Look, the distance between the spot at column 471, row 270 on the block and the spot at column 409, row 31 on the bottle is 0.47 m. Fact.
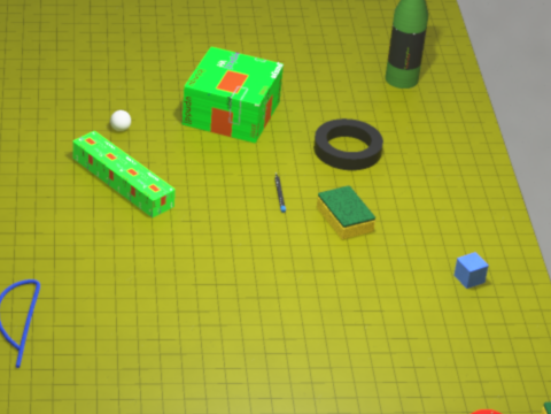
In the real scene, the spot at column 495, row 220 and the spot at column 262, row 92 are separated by 0.38 m, point to point.
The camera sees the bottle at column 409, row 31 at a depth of 2.53 m.
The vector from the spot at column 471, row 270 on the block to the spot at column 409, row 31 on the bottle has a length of 0.47 m.
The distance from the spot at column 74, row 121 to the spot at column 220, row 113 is 0.22 m.
